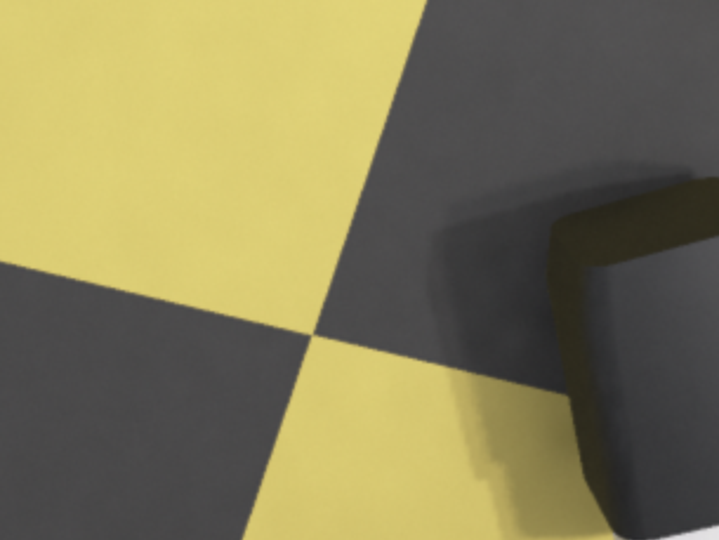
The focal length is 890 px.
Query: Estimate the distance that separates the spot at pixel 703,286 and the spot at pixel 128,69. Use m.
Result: 0.061
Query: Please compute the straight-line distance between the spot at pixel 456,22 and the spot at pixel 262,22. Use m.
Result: 0.019
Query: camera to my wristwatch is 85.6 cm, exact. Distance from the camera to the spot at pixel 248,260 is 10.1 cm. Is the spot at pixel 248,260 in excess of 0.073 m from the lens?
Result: Yes
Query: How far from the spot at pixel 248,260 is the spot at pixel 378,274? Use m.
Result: 0.015
